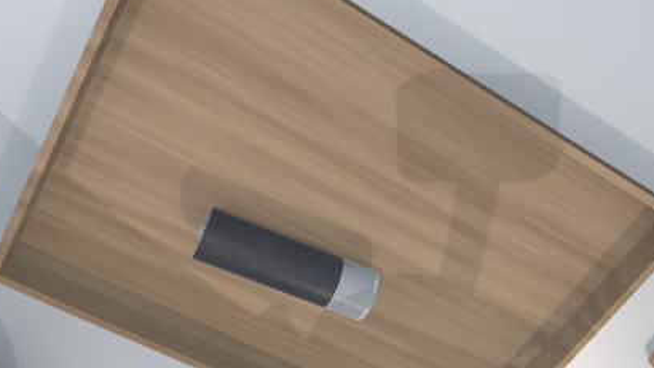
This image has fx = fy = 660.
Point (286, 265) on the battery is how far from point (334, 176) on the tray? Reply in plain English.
In the real scene, point (334, 176) on the tray and point (286, 265) on the battery are separated by 3.9 cm, point to point.
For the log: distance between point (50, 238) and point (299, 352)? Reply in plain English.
Measured in 3D, the distance from point (50, 238) to point (299, 352) is 11.3 cm.
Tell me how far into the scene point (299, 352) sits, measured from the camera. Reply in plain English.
The camera sees point (299, 352) at a depth of 28.4 cm.
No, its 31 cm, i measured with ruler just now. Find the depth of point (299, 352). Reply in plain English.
The distance between the lens and point (299, 352) is 31 cm.
